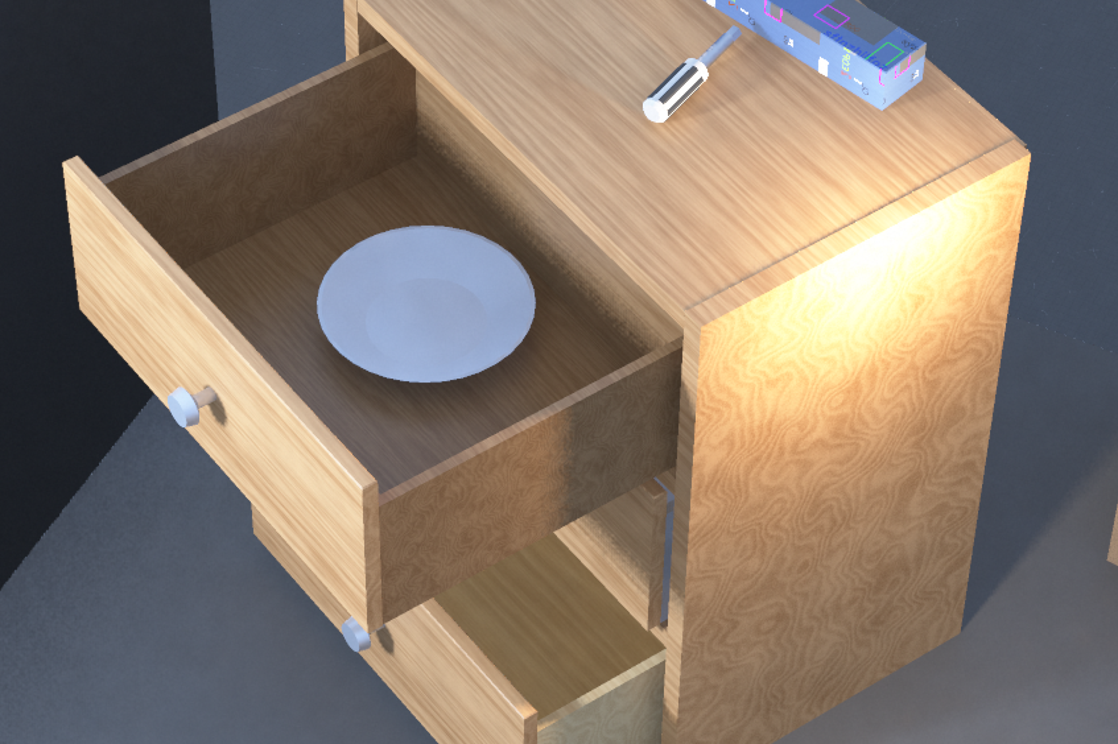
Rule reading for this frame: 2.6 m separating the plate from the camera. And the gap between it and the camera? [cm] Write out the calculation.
Distance from the camera = 260.0 cm (given)
There's nothing to calculate: the depth is 260.0 cm.
